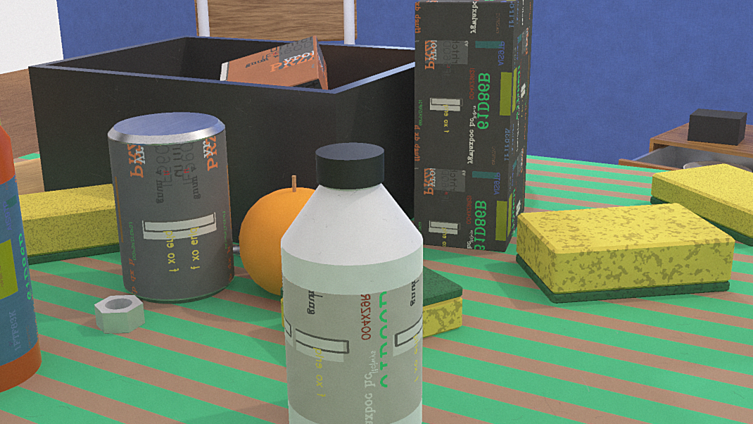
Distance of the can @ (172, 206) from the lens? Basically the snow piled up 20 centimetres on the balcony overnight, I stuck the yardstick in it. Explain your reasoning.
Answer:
Physical size ≈ 7.1 cm
Opposite edges: (116, 213), (229, 202)
Size in the image = √((229 - 116)² + (213 - 202)²) = 114 px
Focal length ≈ 910 px
Depth = focal length · physical size / size in the image = 910 · 7.1 / 114 = 56.7 cm
